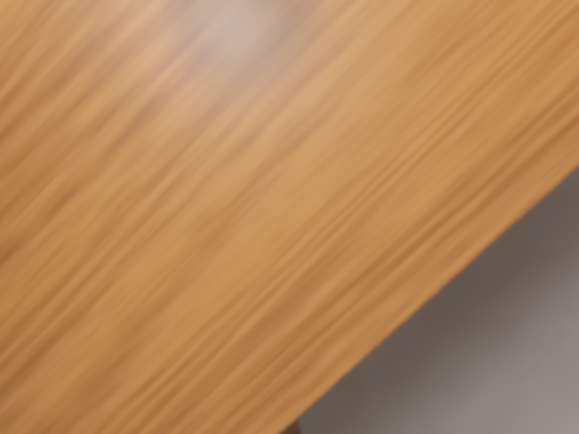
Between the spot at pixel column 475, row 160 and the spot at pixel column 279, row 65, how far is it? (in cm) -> 13.2 centimeters
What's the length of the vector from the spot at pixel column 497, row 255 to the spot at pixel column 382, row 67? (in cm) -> 72.2 centimeters
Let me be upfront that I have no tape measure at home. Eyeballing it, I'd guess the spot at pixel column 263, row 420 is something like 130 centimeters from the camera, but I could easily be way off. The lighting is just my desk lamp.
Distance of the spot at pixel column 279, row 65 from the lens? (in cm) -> 45.2 centimeters
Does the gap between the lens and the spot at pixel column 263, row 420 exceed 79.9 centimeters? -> nope
